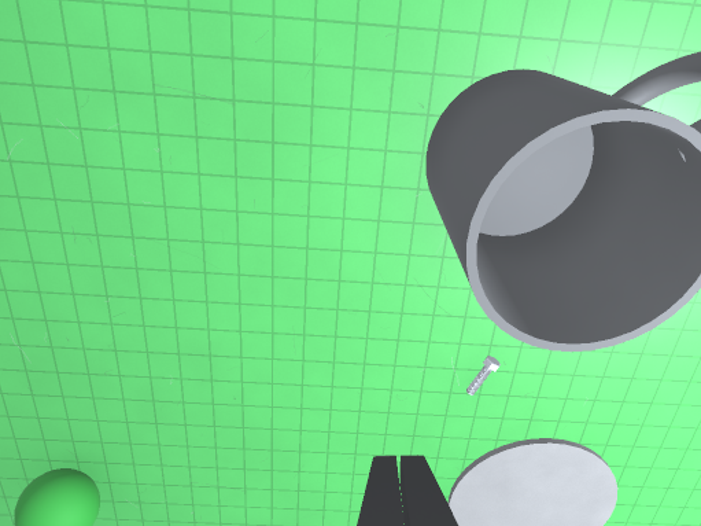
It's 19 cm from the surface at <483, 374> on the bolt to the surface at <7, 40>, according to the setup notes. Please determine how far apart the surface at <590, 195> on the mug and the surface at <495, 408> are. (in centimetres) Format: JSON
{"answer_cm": 9.6}
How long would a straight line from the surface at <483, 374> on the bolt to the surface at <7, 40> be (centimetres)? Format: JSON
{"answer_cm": 19}
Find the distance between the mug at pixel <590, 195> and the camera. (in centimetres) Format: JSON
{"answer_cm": 16.7}
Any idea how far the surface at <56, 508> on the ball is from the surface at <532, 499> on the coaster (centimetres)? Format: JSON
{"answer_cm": 19.8}
